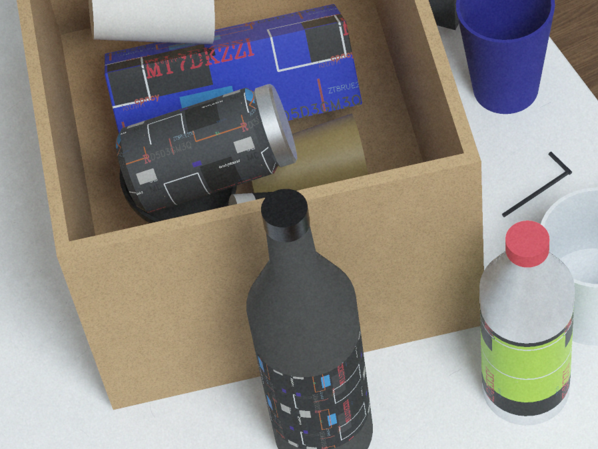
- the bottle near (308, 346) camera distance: 4.1 ft
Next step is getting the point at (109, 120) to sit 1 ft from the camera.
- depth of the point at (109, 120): 5.3 ft
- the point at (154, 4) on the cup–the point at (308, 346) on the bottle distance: 1.2 ft
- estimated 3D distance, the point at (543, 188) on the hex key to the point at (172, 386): 1.1 ft
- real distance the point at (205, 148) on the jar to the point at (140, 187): 0.2 ft
